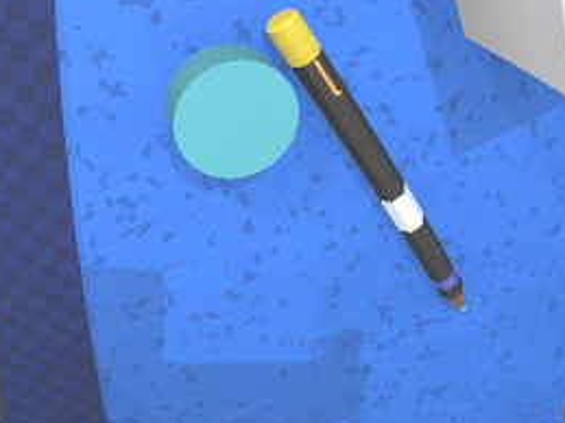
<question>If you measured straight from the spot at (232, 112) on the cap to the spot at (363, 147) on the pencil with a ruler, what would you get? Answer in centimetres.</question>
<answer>4.4</answer>
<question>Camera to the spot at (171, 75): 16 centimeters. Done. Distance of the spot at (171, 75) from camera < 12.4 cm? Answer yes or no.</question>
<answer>no</answer>
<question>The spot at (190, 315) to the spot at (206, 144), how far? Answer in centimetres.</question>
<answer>6.9</answer>
